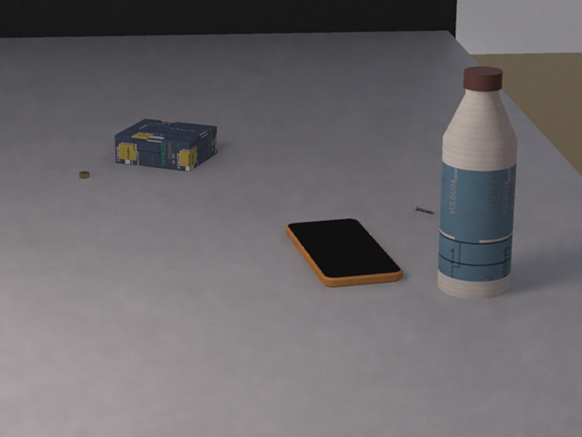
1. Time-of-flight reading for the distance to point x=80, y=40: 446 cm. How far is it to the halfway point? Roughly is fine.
It works out to 223 cm.
